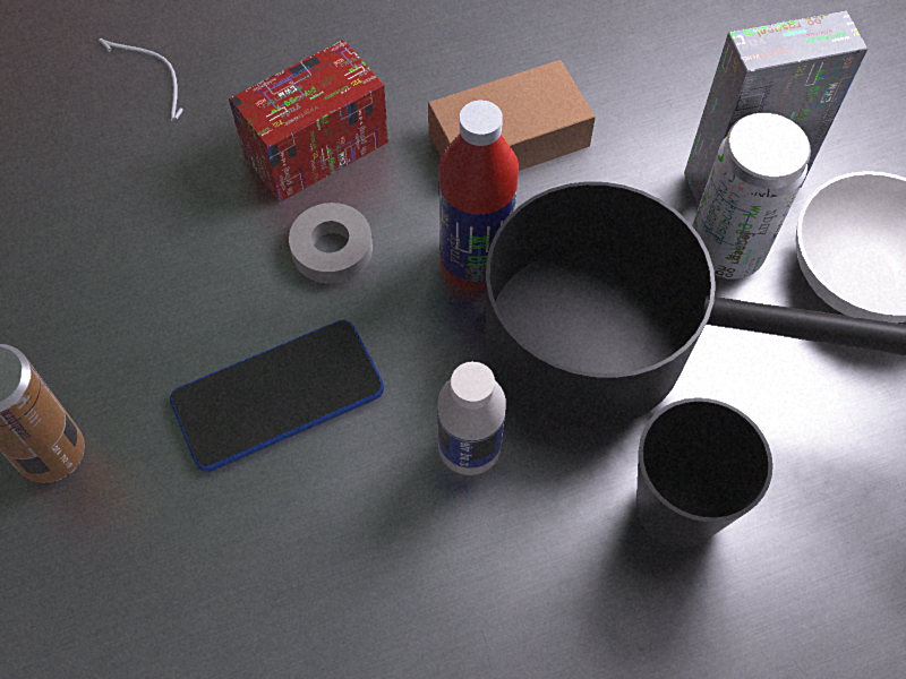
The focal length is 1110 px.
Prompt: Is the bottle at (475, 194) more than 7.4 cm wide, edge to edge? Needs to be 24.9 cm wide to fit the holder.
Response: No

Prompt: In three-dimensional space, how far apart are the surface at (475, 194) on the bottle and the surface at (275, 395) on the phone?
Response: Around 22.5 cm

